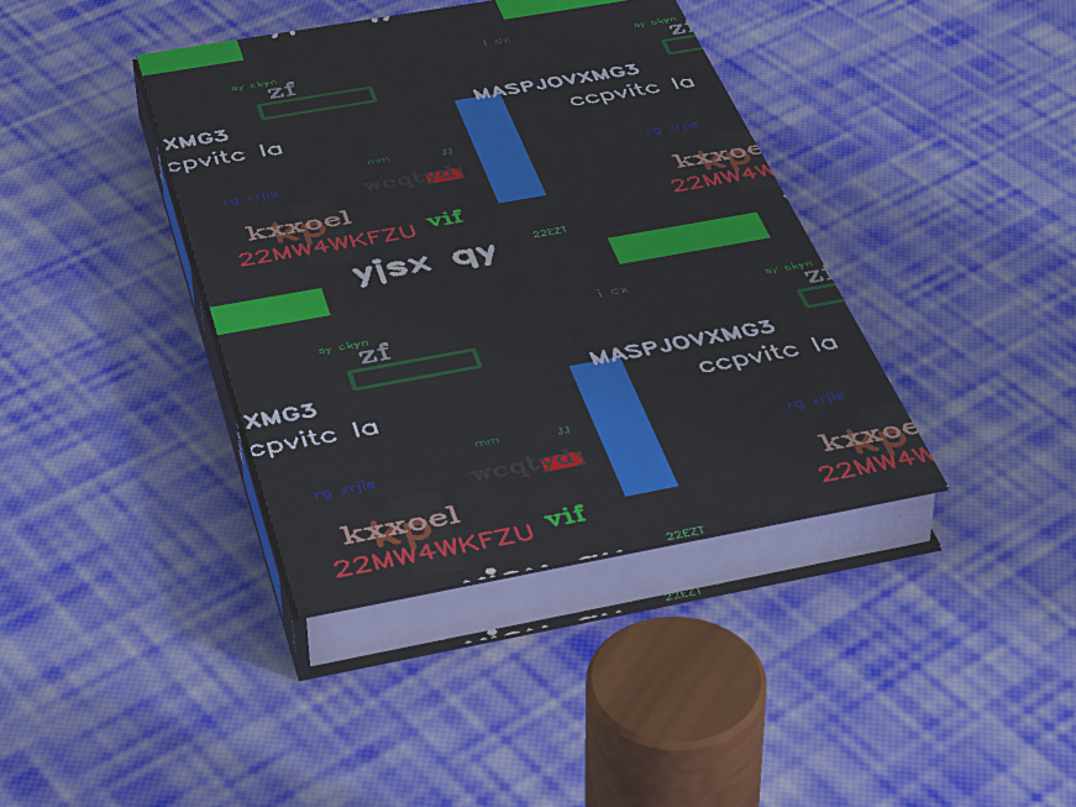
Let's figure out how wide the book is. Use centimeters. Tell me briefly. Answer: The book: about 12 cm.
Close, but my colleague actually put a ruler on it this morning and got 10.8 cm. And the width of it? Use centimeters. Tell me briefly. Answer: The stated value is 10.8 cm.
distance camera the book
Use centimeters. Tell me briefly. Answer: Depth: 48.7 cm.
